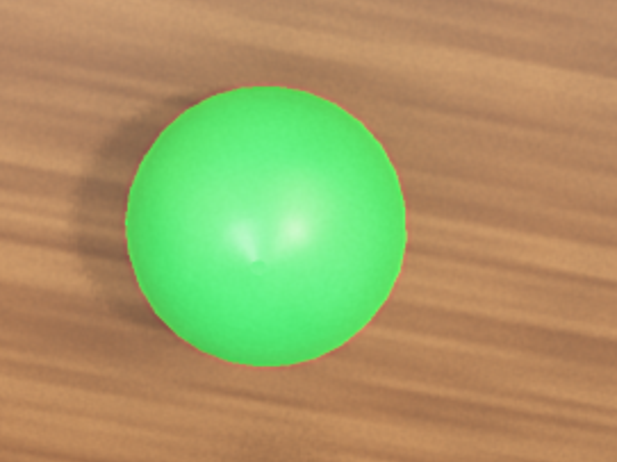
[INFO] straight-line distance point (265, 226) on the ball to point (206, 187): 1 centimeter
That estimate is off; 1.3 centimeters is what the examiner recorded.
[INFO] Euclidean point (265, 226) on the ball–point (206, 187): 1.3 centimeters
